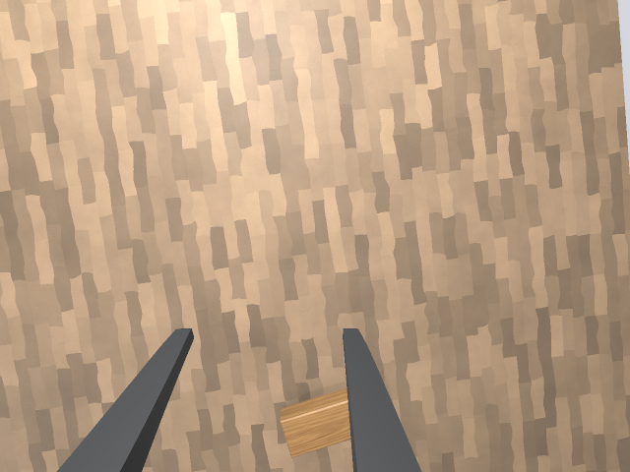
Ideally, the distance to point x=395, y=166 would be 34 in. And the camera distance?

11.7 in

